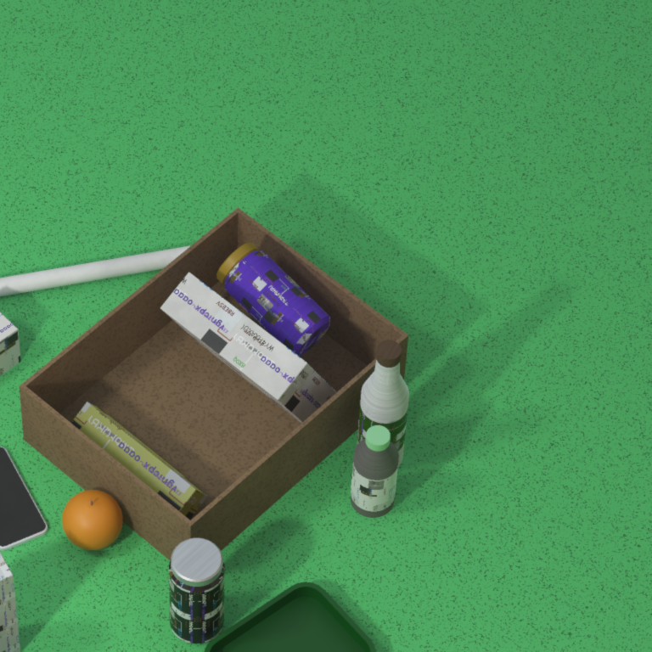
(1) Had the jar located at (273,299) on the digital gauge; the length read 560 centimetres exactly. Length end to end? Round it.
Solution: I think there's been a mix-up: it looks like 16 centimetres, not 560 centimetres.
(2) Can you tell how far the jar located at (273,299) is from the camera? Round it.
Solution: ~372 centimetres.
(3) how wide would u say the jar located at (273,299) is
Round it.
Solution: ~7 centimetres.
